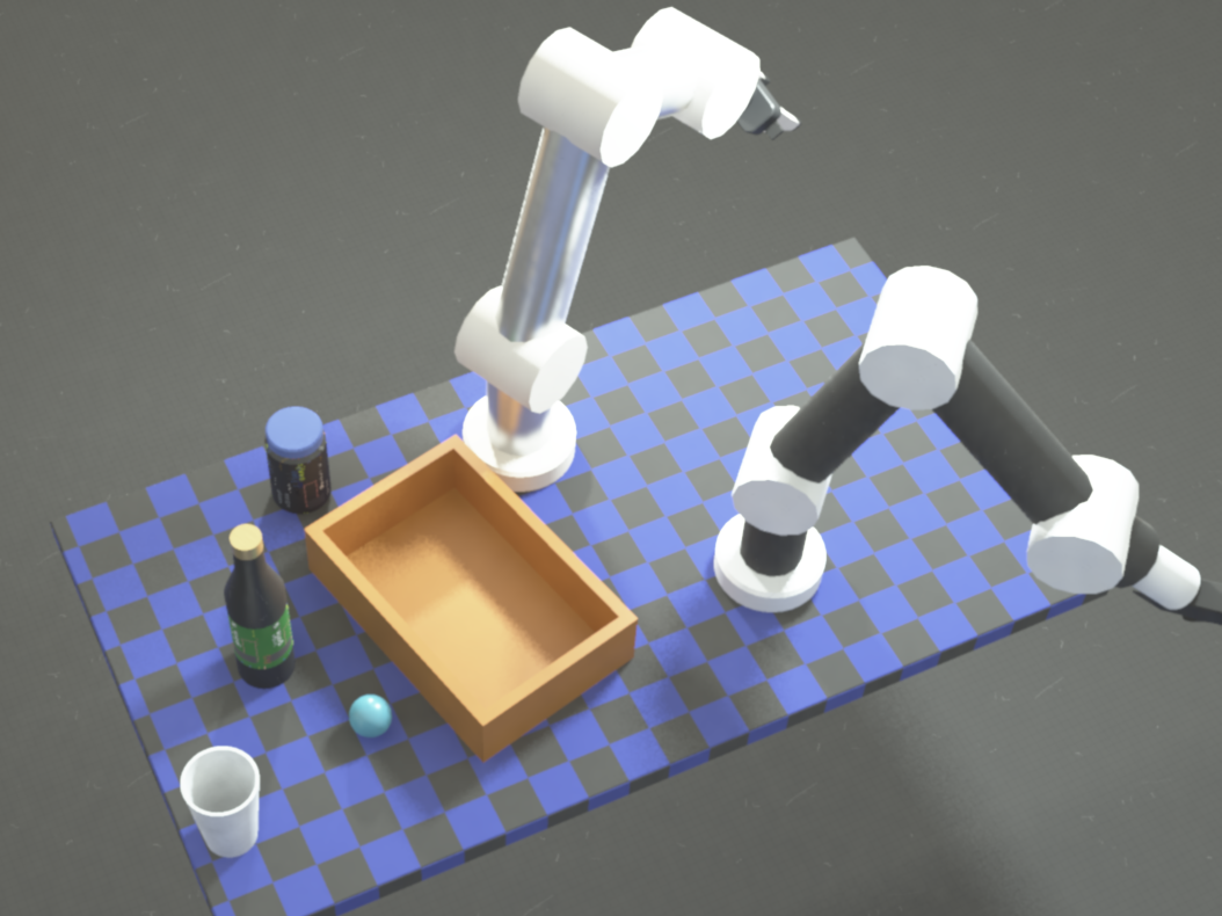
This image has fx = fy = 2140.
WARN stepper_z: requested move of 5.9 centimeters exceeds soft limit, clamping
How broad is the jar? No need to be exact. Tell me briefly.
I'd put it at 6 centimeters.
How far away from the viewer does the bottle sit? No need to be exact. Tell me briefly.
About 208 centimeters from the camera.
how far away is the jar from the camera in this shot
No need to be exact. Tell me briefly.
Its depth is about 224 centimeters.
